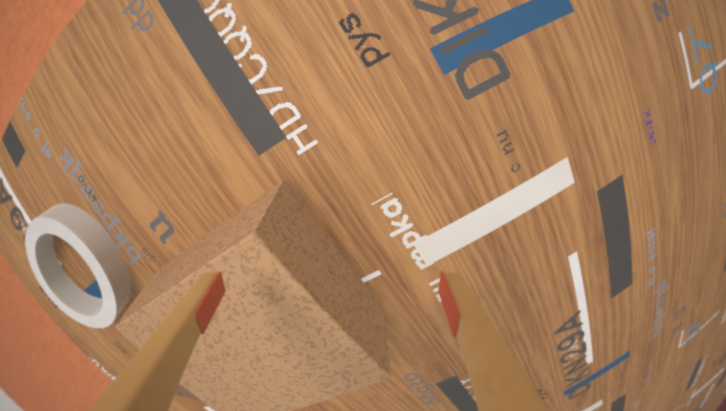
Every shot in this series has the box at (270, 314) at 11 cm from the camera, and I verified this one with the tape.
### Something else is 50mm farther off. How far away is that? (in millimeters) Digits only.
160

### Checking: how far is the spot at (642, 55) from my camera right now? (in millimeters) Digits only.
114

